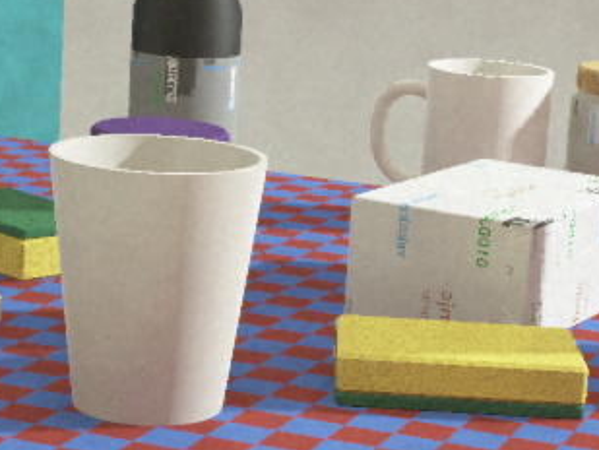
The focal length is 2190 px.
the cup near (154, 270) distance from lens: 89 cm
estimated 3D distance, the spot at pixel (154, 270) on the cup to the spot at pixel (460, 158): 45.8 cm
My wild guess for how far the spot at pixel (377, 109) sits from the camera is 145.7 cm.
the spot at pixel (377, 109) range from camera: 136.4 cm
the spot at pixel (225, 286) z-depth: 90.8 cm
